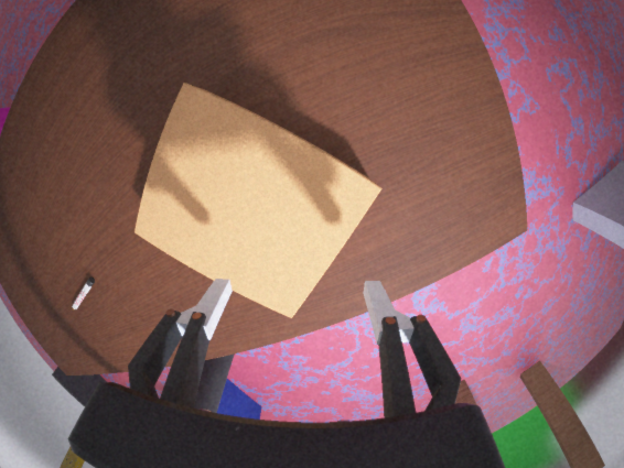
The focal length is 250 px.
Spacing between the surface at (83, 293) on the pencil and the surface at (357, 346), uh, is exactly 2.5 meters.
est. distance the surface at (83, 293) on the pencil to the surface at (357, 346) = 2.5 meters
